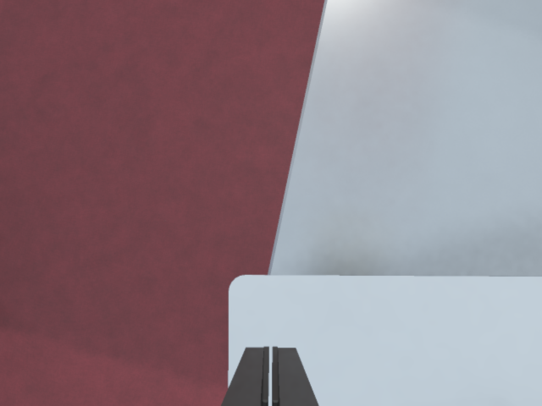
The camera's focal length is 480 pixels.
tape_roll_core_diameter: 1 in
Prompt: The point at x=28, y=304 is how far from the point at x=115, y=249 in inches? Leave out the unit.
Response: 11.6

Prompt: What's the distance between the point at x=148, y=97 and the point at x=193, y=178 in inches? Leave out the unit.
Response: 10.4

